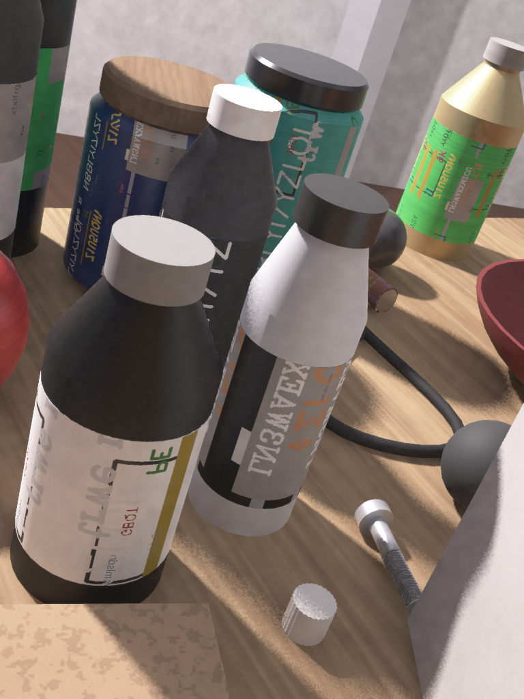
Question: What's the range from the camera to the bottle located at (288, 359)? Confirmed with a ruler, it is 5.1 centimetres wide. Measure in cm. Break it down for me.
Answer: Physical size ≈ 5.1 cm (your figure)
Edges: (233, 337), (346, 374)
Size in pixels = √((346 − 233)² + (374 − 337)²) = 119 px
Focal length ≈ 860 px
Depth = focal length × physical size / size in pixels = 860 × 5.1 / 119 = 36.9 cm
